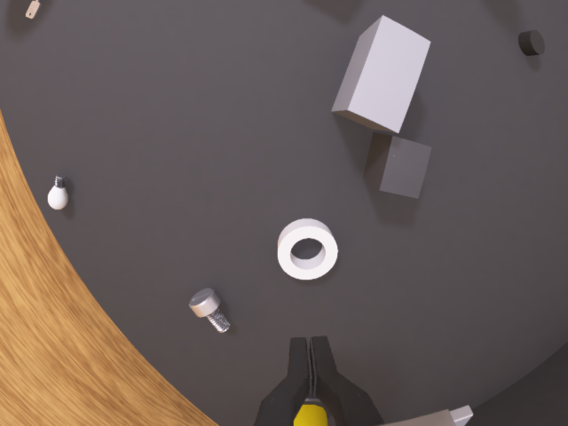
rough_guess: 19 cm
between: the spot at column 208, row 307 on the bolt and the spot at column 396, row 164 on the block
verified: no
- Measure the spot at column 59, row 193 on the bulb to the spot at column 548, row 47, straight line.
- Estimated: 58.7 cm.
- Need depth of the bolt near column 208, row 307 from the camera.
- Looks like 25.2 cm.
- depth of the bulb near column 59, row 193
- Roughly 22 cm from the viewpoint.
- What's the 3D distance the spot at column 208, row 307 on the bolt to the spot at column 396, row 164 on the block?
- It's about 20.9 cm.
